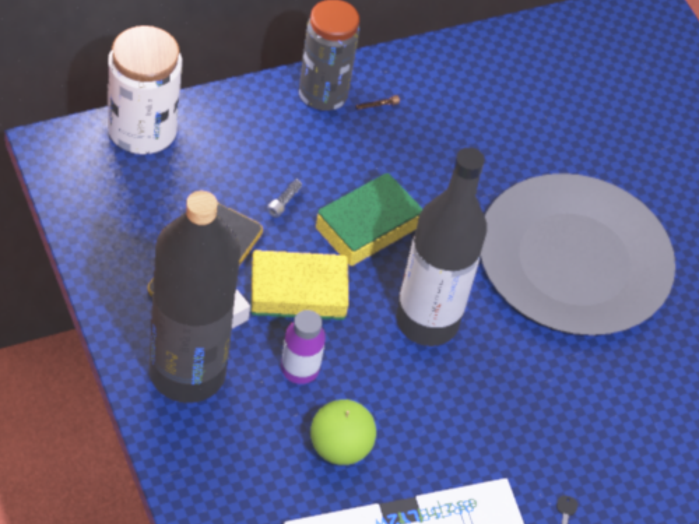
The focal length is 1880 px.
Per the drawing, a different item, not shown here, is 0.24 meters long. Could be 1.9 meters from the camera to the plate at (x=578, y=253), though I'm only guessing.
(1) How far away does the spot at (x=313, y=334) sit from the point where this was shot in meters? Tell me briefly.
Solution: About 2.1 meters.
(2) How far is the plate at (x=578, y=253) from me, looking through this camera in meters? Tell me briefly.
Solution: Around 2.3 meters.
